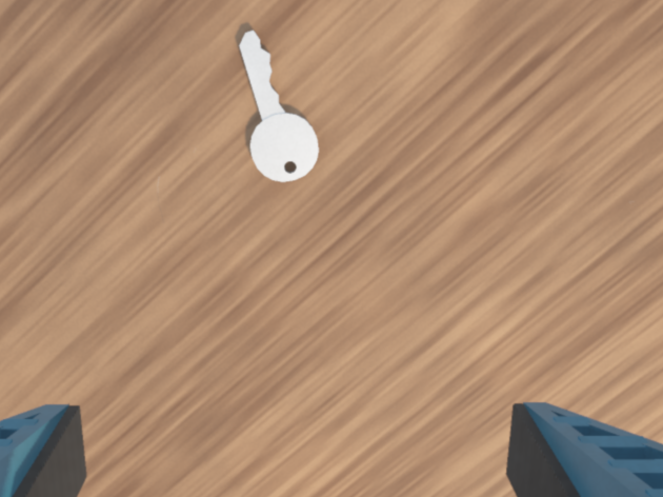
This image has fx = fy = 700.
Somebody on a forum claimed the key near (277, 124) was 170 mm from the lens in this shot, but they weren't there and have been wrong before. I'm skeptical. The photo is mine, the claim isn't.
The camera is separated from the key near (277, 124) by 215 mm.
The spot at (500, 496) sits 257 mm from the camera.
